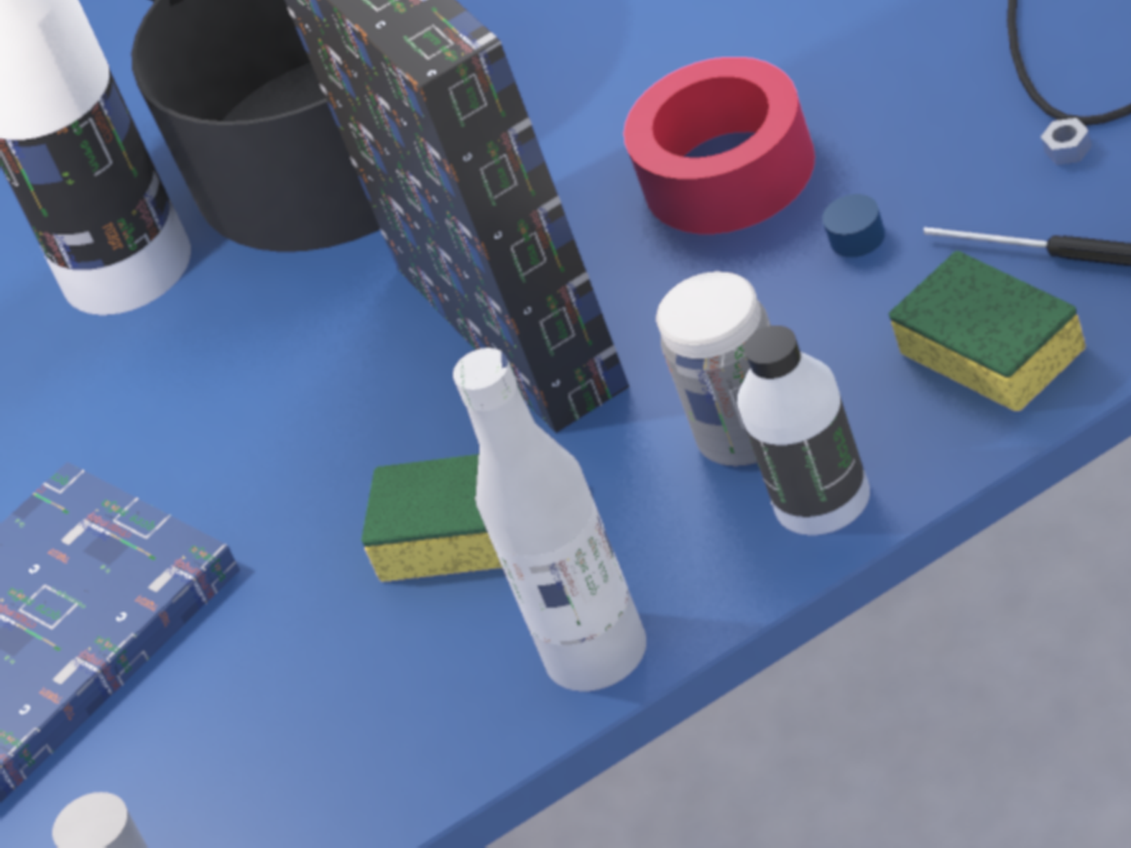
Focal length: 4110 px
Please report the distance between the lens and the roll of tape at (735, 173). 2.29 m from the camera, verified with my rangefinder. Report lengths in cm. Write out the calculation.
Distance from the camera = 229.0 cm (as stated)
So the depth is 229.0 cm.
